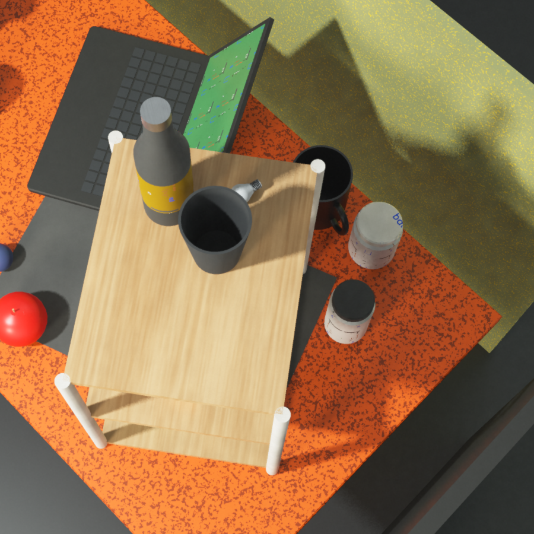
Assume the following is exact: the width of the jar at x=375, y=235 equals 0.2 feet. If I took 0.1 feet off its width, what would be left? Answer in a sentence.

It works out to 0.1 feet.

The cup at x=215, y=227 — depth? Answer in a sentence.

That's 3.7 feet.

